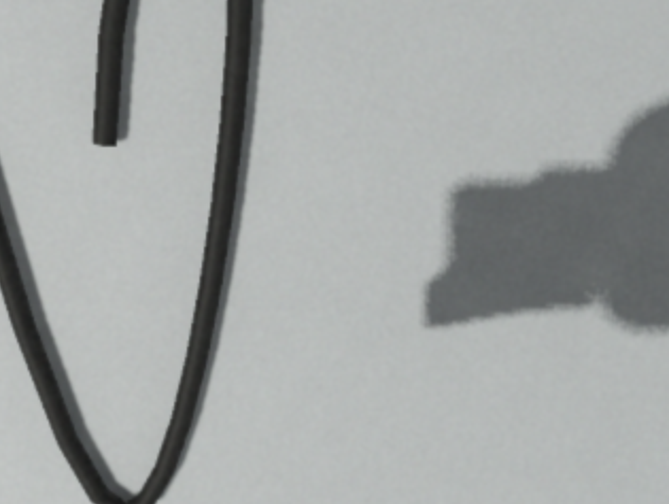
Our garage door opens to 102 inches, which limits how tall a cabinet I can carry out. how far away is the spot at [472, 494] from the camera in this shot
About 8 inches.

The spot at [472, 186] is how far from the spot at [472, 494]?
About 3 inches.

